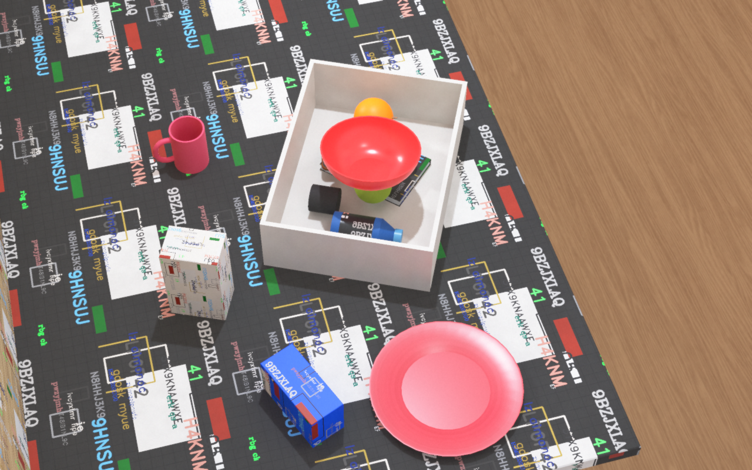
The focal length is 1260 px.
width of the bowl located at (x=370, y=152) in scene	0.18 m
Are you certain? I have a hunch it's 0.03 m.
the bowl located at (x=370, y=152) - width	0.18 m
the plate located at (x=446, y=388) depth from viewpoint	2.09 m
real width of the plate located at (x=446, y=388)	0.26 m
